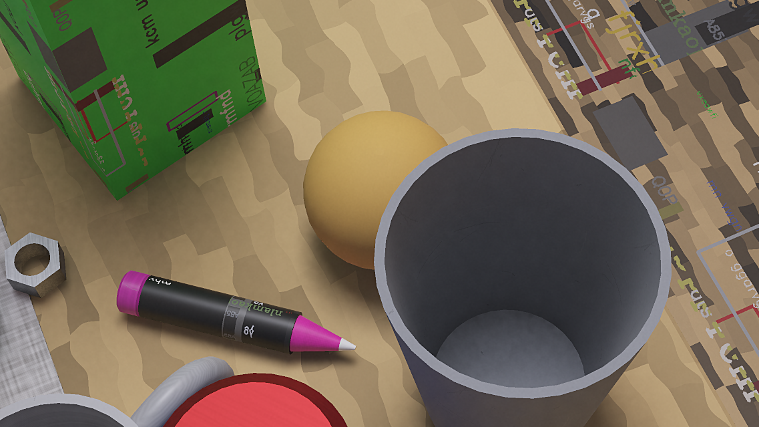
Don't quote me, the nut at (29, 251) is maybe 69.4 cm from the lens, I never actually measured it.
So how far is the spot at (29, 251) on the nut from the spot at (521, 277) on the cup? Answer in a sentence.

The direct distance between the spot at (29, 251) on the nut and the spot at (521, 277) on the cup works out to 18 cm.

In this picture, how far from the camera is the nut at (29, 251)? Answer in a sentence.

In camera coordinates, the nut at (29, 251) has a depth of 52.8 cm.

